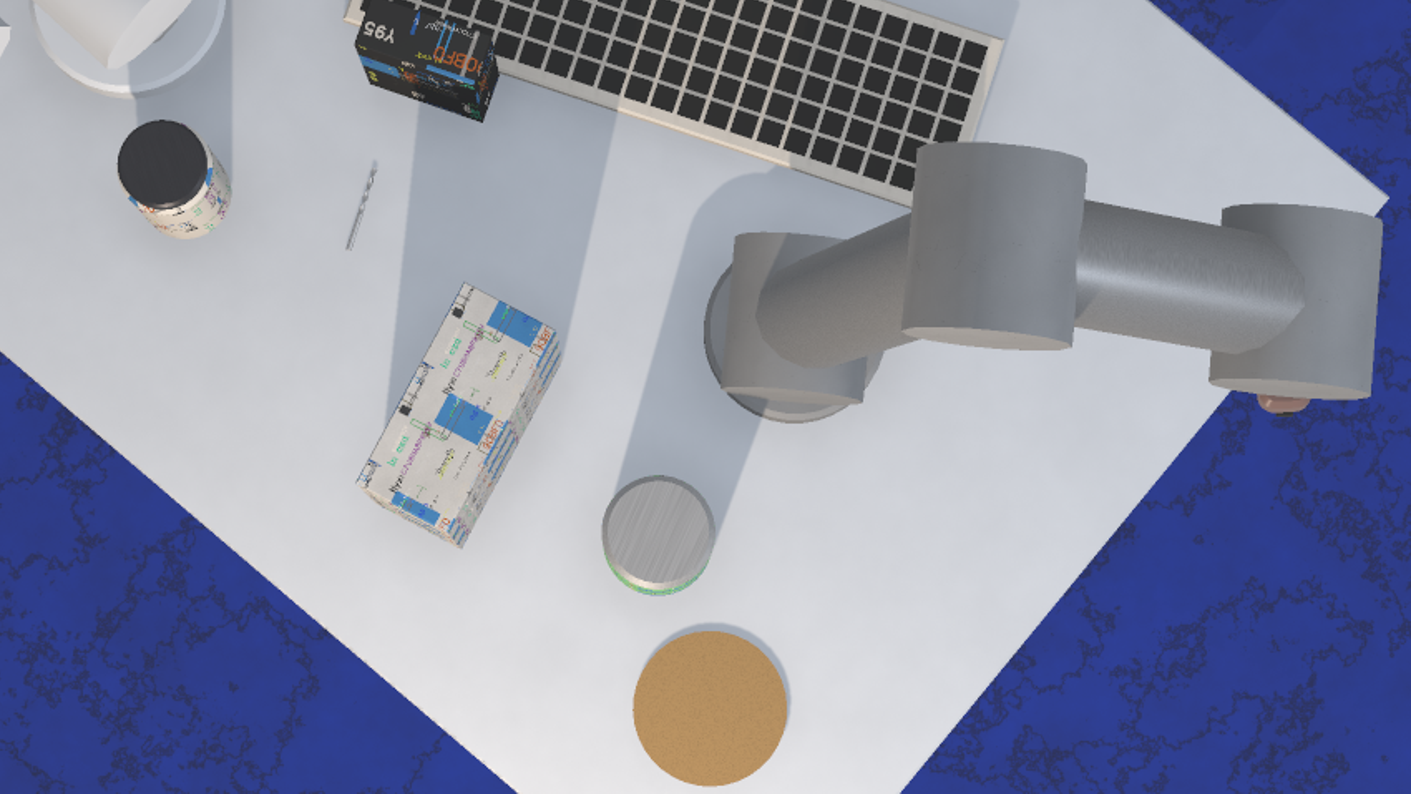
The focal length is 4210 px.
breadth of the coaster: 0.1 meters
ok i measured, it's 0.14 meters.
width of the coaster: 0.14 meters
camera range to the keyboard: 3.91 meters
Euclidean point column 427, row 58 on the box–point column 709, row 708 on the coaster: 0.65 meters
